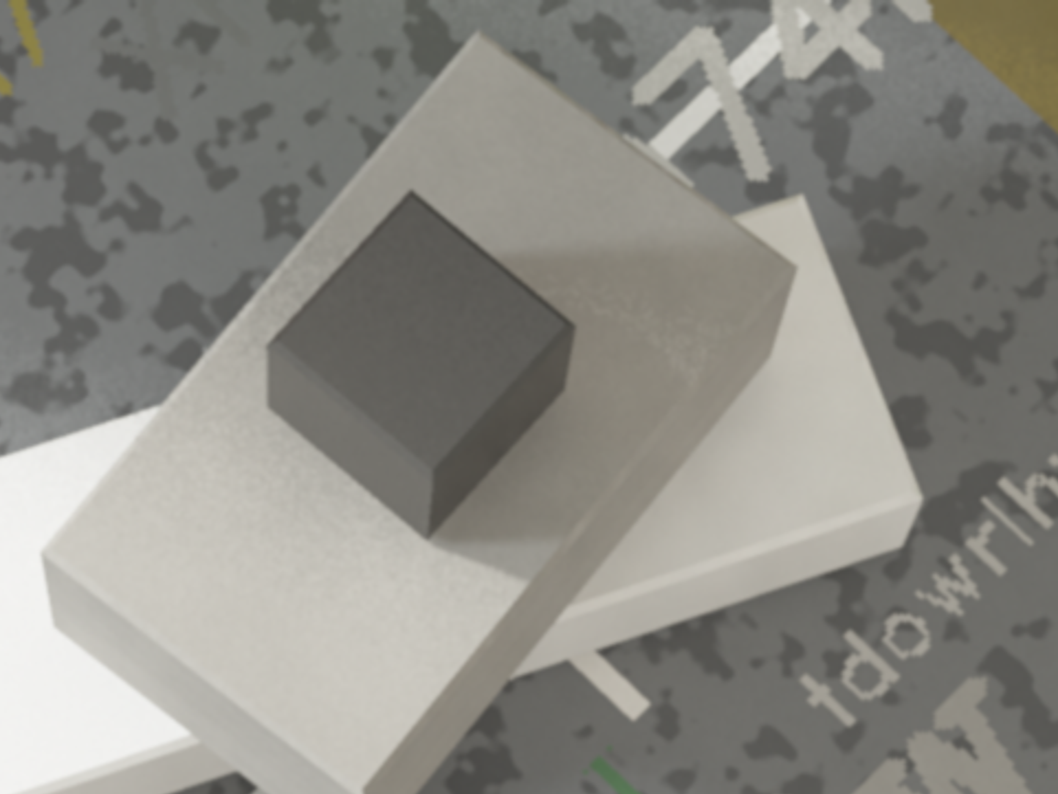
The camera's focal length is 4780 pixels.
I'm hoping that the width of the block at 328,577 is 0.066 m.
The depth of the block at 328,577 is 0.531 m.
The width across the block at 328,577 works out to 0.052 m.
